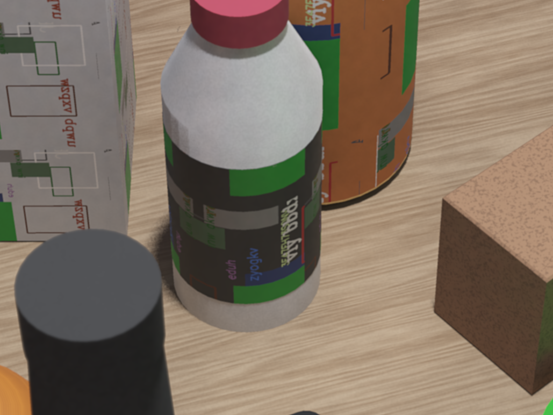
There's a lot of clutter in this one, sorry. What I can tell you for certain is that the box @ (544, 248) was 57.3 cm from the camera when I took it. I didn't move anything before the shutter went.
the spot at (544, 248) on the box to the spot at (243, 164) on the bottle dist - 8.4 cm
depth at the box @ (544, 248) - 57.3 cm
